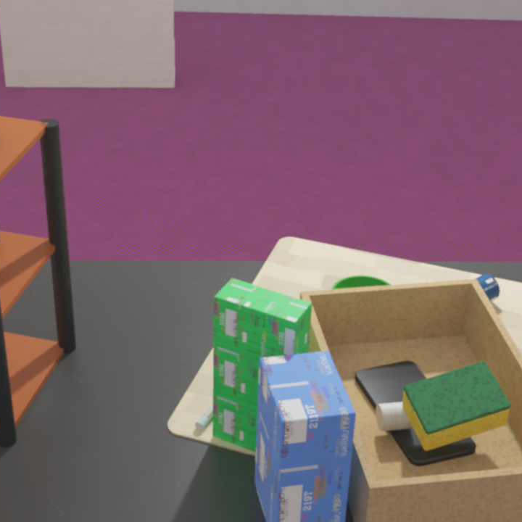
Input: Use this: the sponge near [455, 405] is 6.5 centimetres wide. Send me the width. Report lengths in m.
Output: 0.065 m
